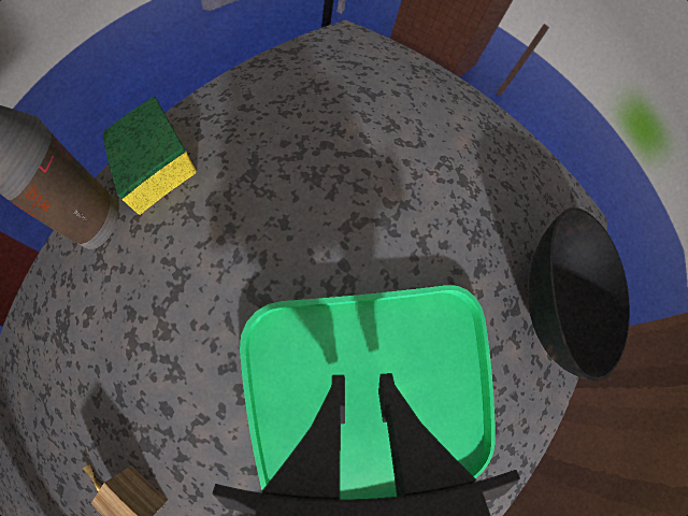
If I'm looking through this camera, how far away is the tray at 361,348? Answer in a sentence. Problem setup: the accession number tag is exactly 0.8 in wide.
The tray at 361,348 has a depth from the camera of 6.8 in.
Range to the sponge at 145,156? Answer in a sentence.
The camera depth at the sponge at 145,156 is 6.3 in.
